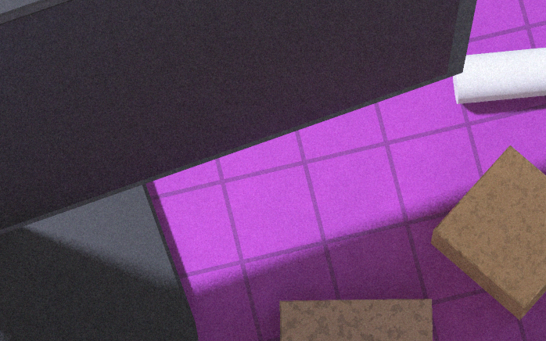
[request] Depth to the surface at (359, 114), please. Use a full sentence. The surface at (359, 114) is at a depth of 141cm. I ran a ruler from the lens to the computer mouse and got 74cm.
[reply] The camera is separated from the surface at (359, 114) by 141cm.
